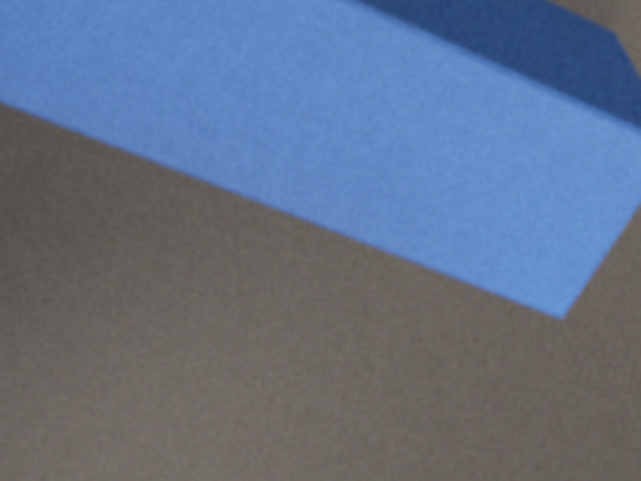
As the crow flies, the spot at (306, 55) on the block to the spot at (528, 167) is 2.8 centimeters.
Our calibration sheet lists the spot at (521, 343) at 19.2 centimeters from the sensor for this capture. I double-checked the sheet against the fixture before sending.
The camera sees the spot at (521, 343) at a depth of 19.2 centimeters.
